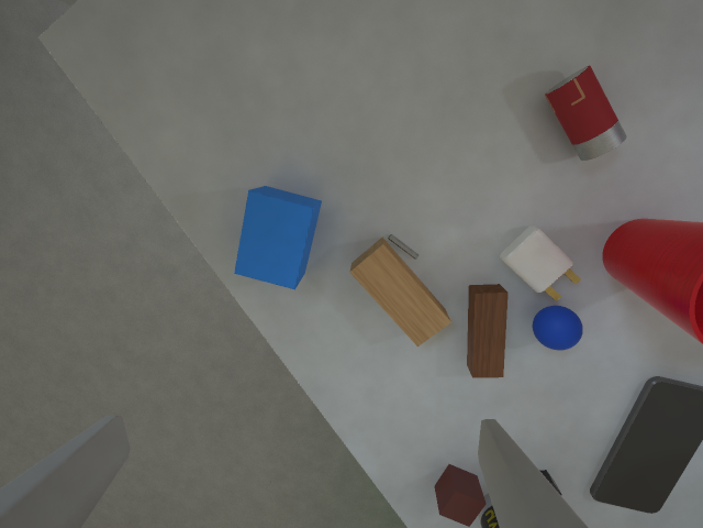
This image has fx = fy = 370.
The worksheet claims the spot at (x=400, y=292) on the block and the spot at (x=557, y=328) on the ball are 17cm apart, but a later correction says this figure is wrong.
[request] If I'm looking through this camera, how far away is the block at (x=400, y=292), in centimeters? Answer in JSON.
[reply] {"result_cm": 32.1}
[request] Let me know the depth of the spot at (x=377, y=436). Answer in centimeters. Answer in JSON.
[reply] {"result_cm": 40.1}
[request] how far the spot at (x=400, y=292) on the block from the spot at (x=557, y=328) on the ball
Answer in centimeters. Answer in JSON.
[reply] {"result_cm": 13.7}
